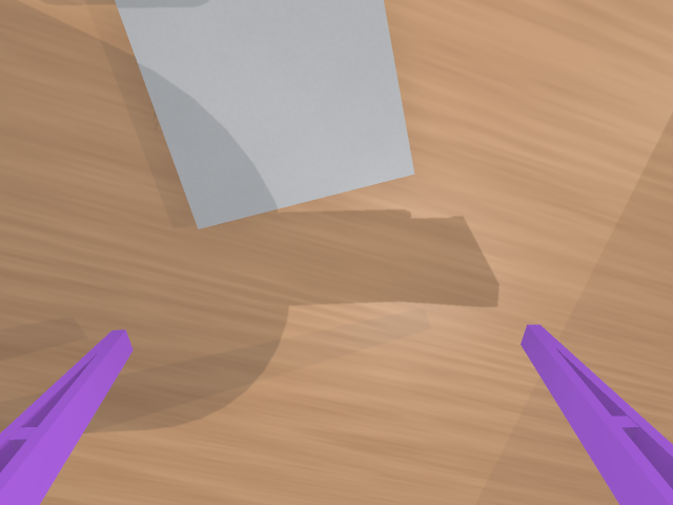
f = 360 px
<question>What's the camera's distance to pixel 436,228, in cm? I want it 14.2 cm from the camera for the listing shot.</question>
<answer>10.3 cm</answer>
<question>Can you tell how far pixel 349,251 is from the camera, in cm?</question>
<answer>10.4 cm</answer>
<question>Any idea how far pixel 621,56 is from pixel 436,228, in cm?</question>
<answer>6.4 cm</answer>
